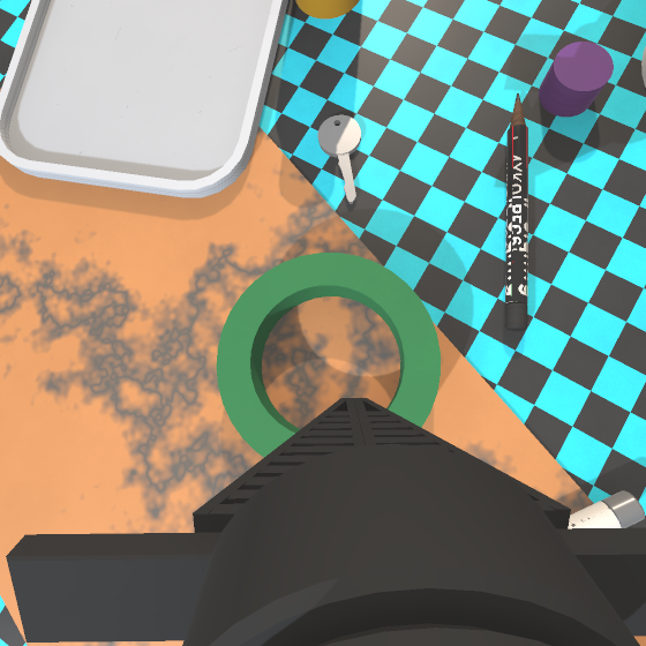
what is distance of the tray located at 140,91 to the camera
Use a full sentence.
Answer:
The scene depth at the tray located at 140,91 is 0.28 m.
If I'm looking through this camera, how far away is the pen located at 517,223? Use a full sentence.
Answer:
The z-distance from the camera to the pen located at 517,223 is 0.234 m.
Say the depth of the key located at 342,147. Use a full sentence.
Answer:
Relative to the camera, the key located at 342,147 sits at a depth of 0.26 m.
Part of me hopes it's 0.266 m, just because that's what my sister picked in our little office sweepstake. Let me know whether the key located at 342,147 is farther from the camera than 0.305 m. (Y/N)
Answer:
N
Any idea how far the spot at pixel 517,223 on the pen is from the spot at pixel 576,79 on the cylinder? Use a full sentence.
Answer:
Going straight from the spot at pixel 517,223 on the pen to the spot at pixel 576,79 on the cylinder covers 0.083 m.
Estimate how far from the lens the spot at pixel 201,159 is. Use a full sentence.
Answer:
Along the camera's viewing axis, the spot at pixel 201,159 is 0.267 m out.
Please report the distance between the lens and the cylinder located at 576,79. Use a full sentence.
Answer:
The cylinder located at 576,79 has a depth from the camera of 0.234 m.
